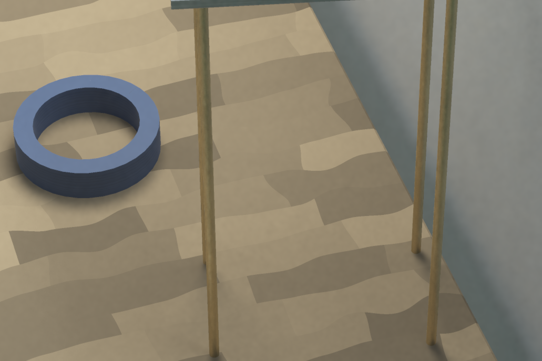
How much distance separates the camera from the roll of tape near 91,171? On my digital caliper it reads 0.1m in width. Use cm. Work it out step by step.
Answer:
True size = 10.0 cm, as given
Opposite edges: (14, 144), (159, 128)
Size in the image = √((159 - 14)² + (144 - 128)²) = 146 px
Focal length ≈ 2290 px
Depth = focal length × true size / size in the image = 2290 × 10.0 / 146 = 156.8 cm
